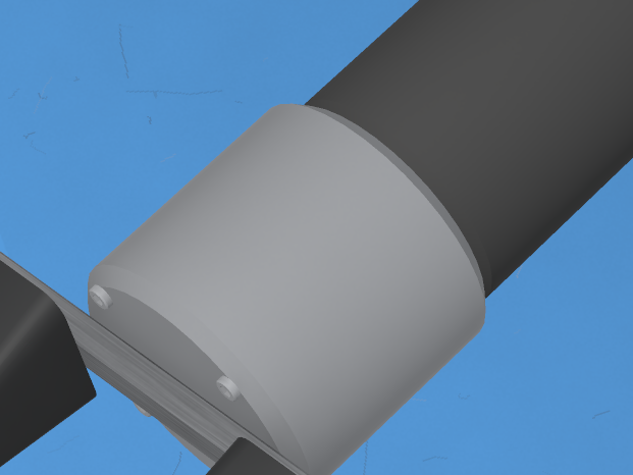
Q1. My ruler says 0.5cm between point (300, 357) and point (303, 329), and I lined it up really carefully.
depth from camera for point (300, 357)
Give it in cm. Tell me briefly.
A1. Measured from the camera, point (300, 357) is 59.3cm away.

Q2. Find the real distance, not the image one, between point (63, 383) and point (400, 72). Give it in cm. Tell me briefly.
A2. The direct distance between point (63, 383) and point (400, 72) works out to 8.7cm.

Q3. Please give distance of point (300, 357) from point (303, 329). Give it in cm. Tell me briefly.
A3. The direct distance between point (300, 357) and point (303, 329) works out to 0.5cm.

